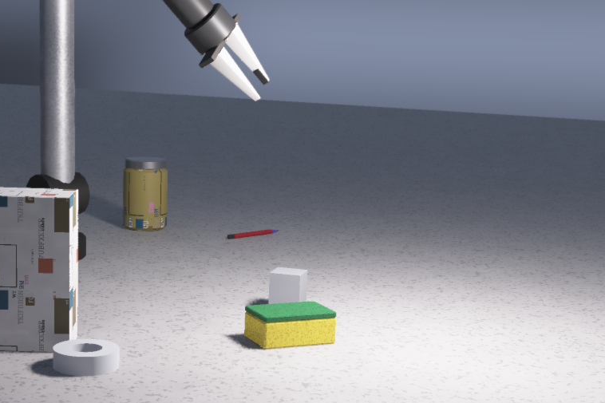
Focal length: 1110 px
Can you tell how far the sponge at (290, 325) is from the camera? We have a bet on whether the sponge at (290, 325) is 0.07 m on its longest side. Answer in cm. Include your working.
Actual span ~ 9.8 cm
Edge pixels: (244, 328), (335, 322)
Span in pixels = sqrt((335 - 244)**2 + (328 - 322)**2) = 91 px
Distance = focal length * actual span / span in pixels = 1110 * 9.8 / 91 = 119.5 cm
